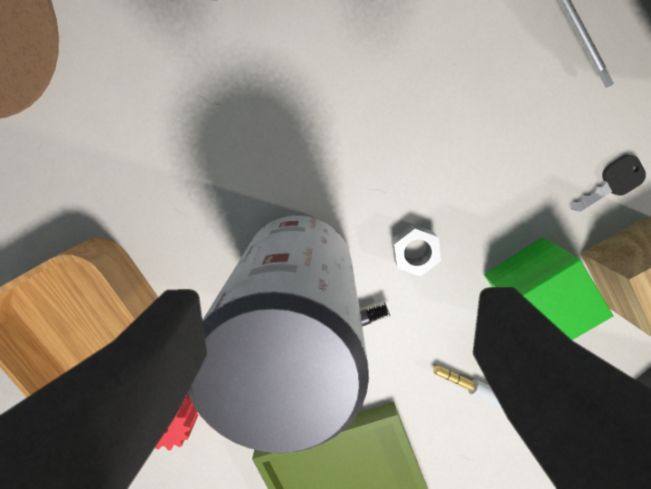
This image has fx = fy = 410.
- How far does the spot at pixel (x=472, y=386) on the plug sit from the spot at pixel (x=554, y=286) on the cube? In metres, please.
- about 0.095 metres
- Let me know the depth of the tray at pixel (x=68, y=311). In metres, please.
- about 0.267 metres
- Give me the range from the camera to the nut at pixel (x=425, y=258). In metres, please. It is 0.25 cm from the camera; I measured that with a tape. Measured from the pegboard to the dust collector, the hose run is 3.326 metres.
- About 0.25 metres, going by the photo. Is 0.25 cm a typo?
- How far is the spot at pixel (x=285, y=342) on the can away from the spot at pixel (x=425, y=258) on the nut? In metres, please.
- about 0.136 metres
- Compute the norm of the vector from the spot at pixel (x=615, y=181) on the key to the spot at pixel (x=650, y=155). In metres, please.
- about 0.025 metres
